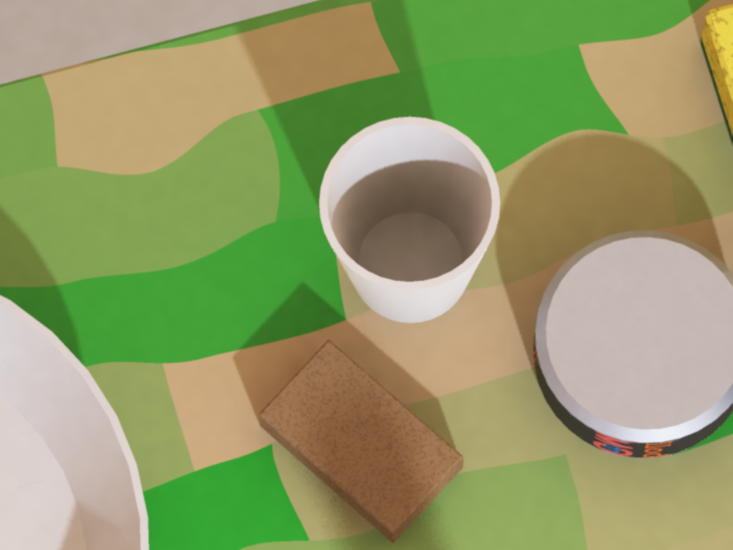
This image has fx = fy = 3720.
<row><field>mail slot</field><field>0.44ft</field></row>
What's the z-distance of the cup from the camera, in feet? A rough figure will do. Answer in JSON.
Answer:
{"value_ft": 5}
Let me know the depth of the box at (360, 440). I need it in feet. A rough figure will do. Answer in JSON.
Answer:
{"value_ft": 5}
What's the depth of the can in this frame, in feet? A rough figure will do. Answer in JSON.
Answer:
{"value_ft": 5}
